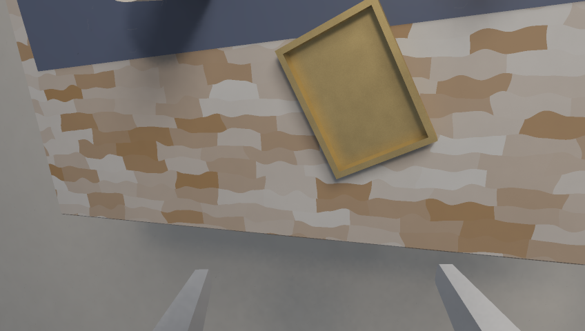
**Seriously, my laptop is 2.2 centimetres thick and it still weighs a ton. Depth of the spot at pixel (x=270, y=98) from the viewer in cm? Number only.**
36.6

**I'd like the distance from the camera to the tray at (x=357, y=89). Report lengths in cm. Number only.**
33.6

